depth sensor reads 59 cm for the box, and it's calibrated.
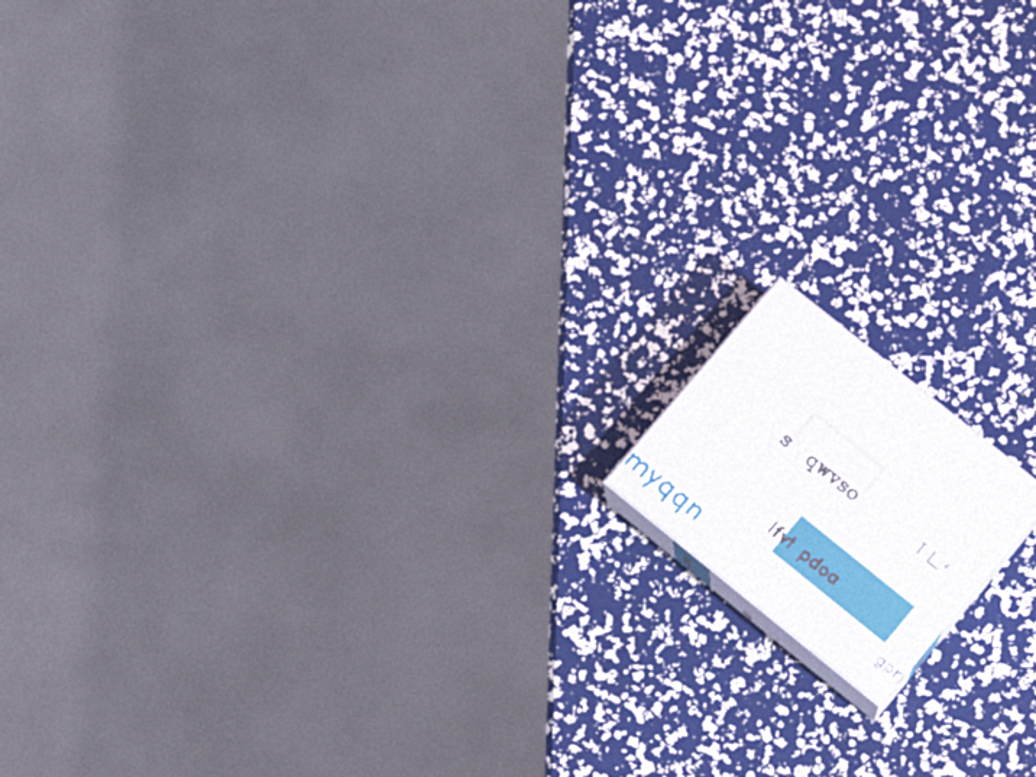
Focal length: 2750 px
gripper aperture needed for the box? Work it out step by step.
Distance ≈ 59.0 cm (from the question)
Edge pixels: (688, 383), (965, 609)
Size in the image = sqrt((965 - 688)^2 + (609 - 383)^2) = 357 px
True size = distance * size in the image / focal length = 59.0 * 357 / 2750 = 7.7 cm
